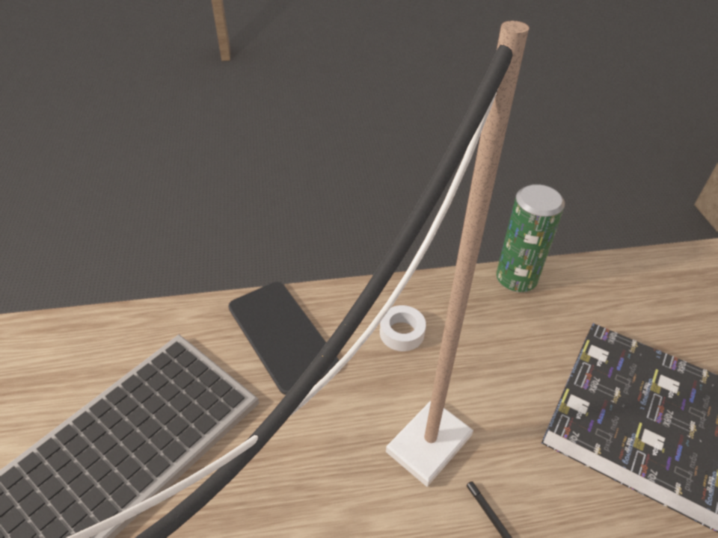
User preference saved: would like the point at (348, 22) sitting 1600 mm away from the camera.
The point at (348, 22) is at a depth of 2828 mm.
